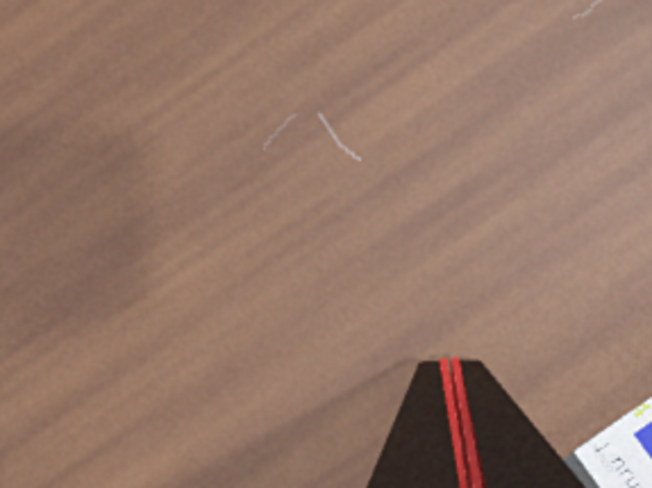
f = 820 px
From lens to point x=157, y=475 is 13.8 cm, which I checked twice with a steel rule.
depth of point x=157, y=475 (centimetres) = 13.8
